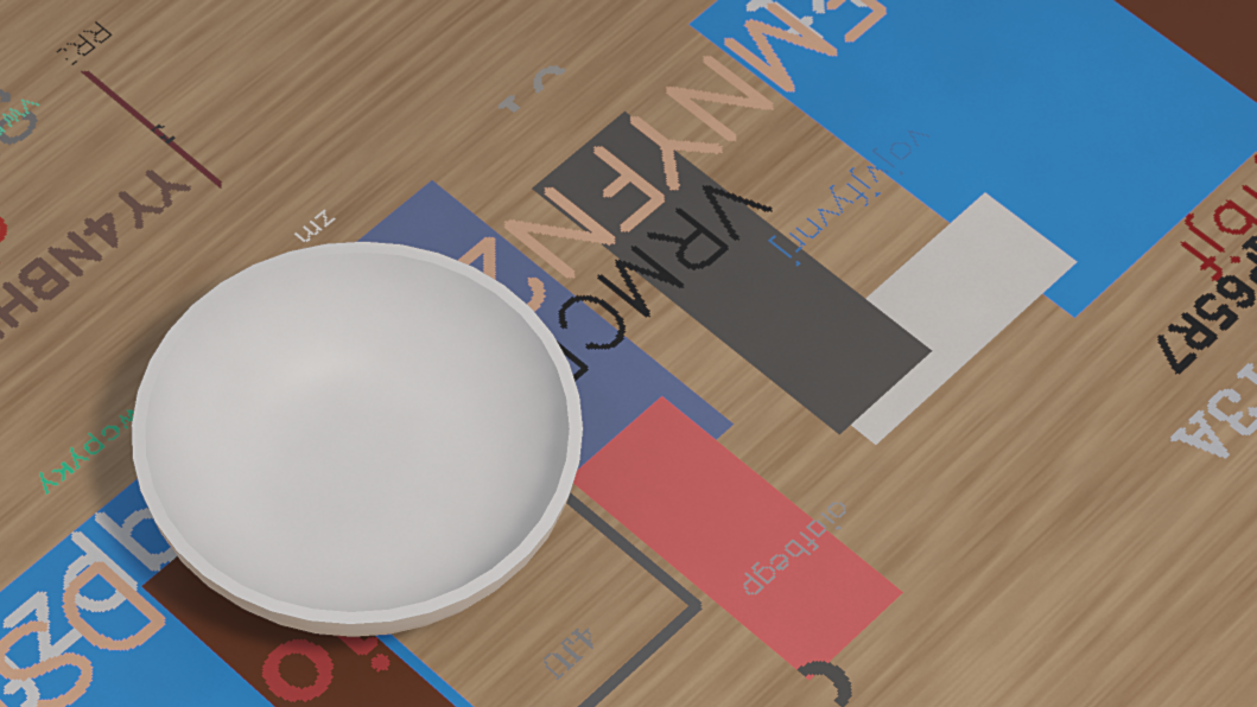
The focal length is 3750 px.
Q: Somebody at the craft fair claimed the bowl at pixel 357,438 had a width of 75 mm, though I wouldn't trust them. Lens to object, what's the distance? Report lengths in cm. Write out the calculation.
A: Real size ≈ 10.2 cm
Opposite edges: (133, 453), (582, 425)
Size in the image = √((582 - 133)² + (453 - 425)²) = 450 px
Distance = focal length · real size / size in the image = 3750 · 10.2 / 450 = 85.0 cm
